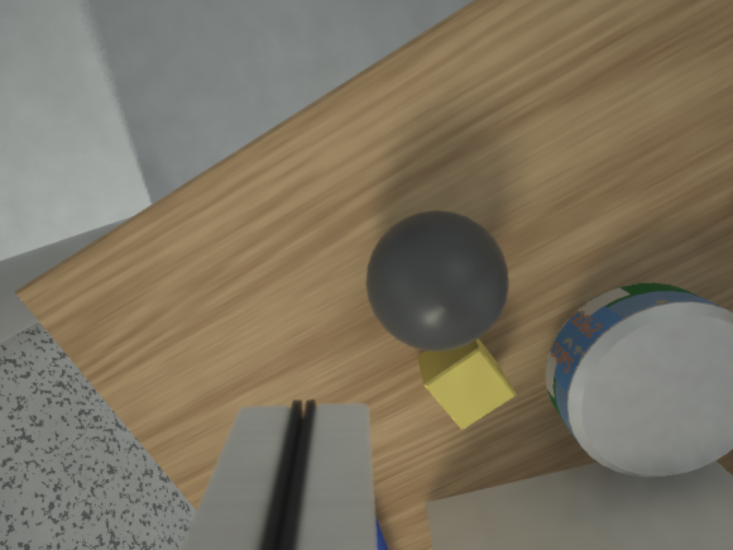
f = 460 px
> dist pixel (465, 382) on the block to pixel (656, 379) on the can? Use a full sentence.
The distance from pixel (465, 382) on the block to pixel (656, 379) on the can is 7.8 cm.
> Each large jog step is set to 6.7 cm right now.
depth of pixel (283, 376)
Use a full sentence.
Pixel (283, 376) sits 23.4 cm from the camera.
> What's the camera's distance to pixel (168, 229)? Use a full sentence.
The depth of pixel (168, 229) is 21.3 cm.
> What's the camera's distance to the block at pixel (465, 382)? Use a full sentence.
Along the camera's viewing axis, the block at pixel (465, 382) is 20.2 cm out.
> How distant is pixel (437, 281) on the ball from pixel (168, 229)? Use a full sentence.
Pixel (437, 281) on the ball and pixel (168, 229) are 12.9 cm apart.
